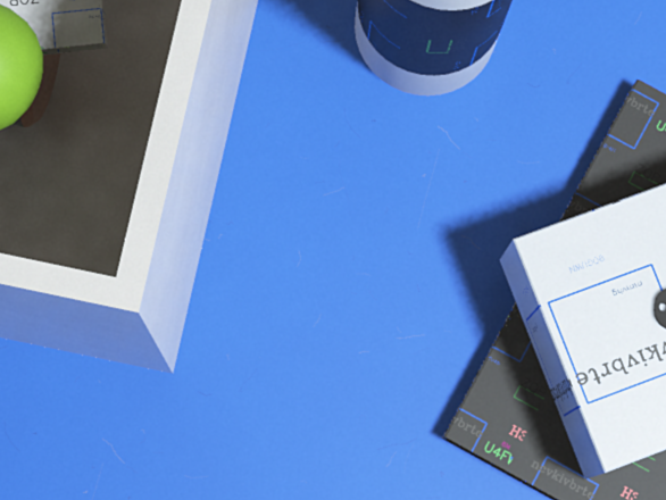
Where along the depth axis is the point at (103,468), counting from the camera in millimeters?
940 millimetres

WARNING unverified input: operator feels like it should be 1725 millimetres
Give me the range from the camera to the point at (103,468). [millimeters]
940 millimetres

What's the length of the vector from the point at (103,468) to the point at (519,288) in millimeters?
229 millimetres

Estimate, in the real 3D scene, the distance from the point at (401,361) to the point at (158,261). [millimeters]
221 millimetres

